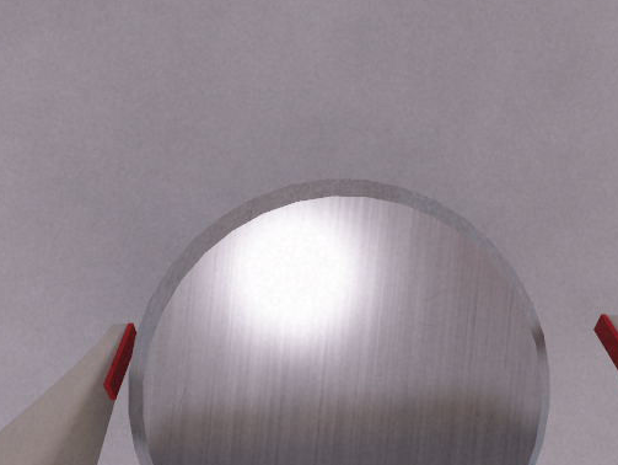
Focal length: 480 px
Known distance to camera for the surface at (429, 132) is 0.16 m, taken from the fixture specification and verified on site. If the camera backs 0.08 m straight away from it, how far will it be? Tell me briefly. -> That would be 0.24 m.
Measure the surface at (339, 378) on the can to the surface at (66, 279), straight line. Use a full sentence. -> Between the surface at (339, 378) on the can and the surface at (66, 279), the distance is 0.094 m.
